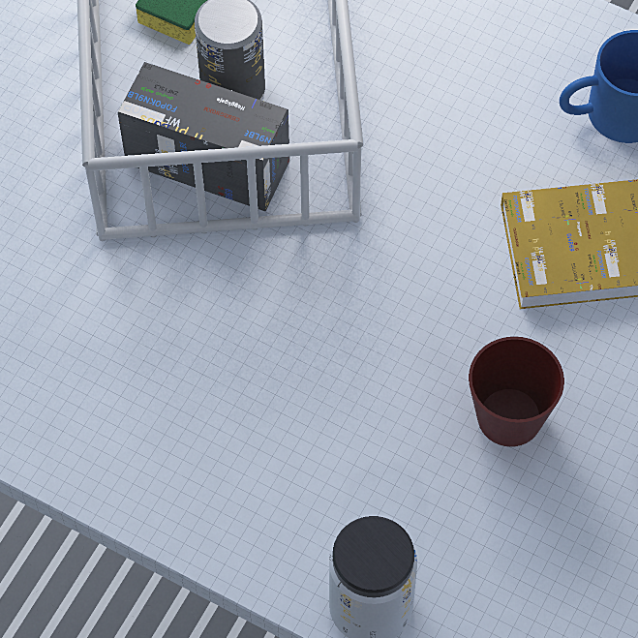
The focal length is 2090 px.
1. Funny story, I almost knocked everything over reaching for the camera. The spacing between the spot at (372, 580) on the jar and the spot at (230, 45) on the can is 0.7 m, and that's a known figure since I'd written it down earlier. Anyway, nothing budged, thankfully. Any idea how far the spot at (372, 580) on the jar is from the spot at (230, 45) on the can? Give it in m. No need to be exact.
0.7 m
